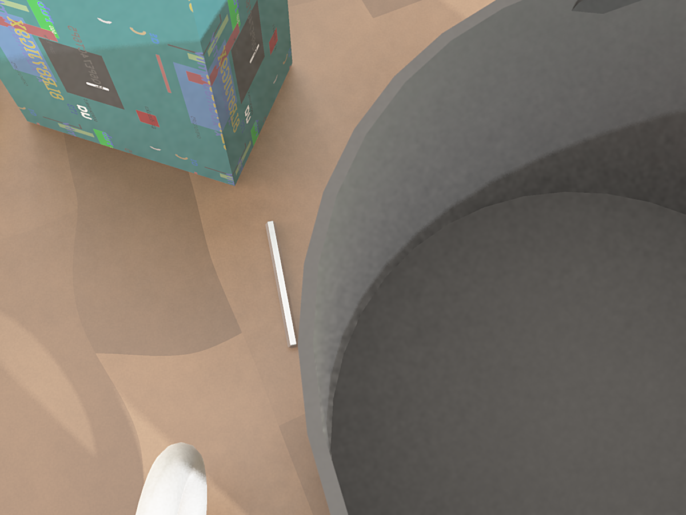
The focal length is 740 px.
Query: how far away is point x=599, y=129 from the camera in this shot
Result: 9.9 in
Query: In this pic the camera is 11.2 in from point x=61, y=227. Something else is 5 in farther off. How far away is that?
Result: 16.2 in
